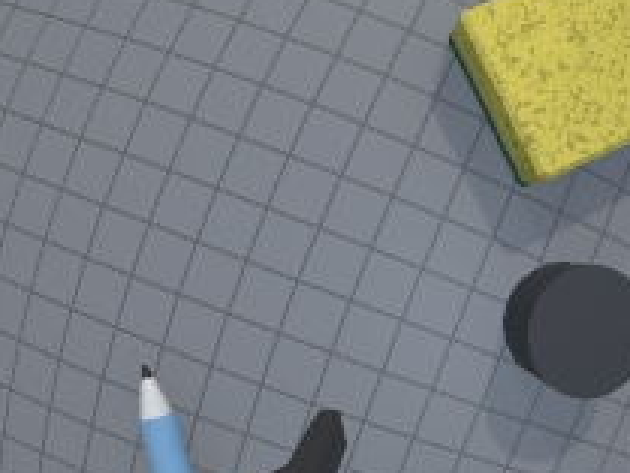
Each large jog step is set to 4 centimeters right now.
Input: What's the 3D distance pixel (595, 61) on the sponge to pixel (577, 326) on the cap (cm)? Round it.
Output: 9 centimeters.
